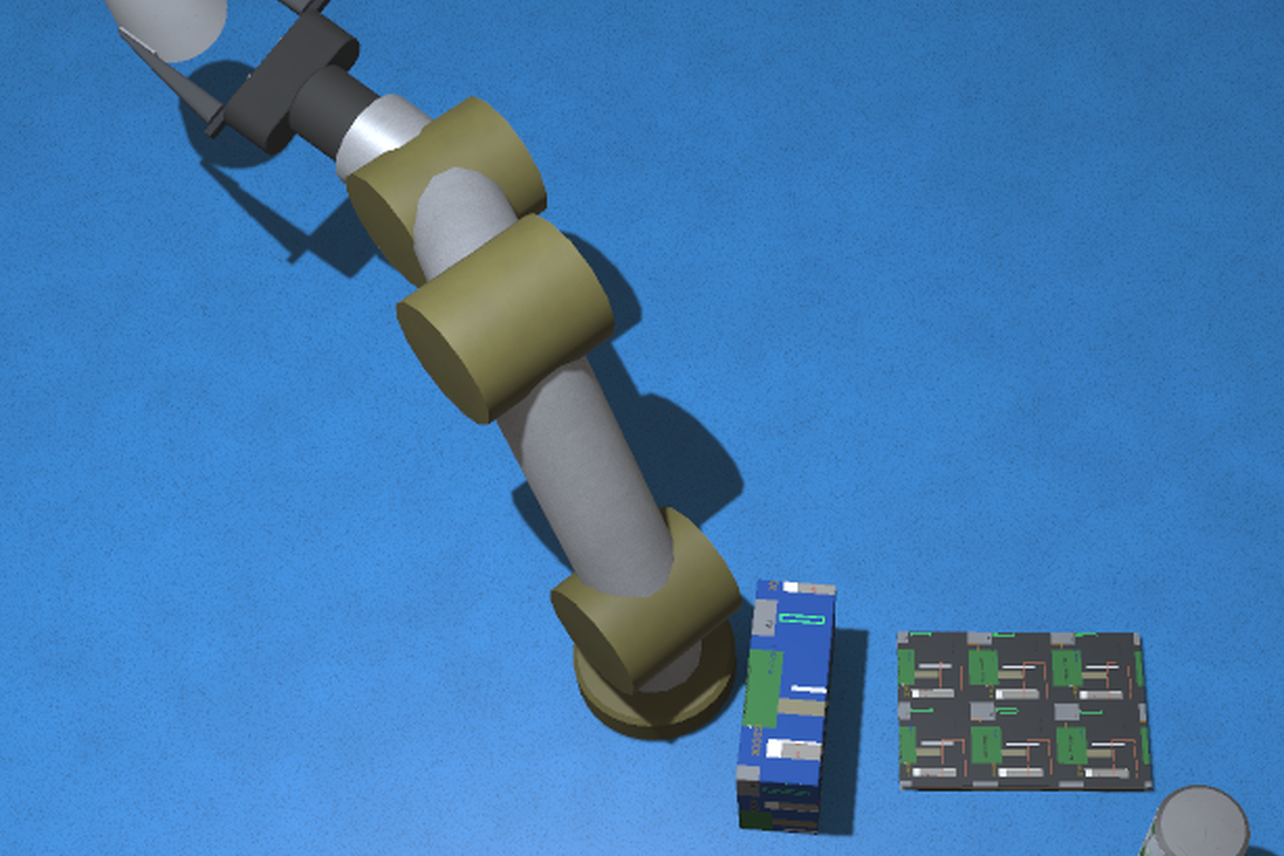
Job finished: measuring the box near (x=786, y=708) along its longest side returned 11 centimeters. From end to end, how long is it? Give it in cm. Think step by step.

True size = 11.0 cm (given)
No estimate is needed, so the answer is 11.0 cm.
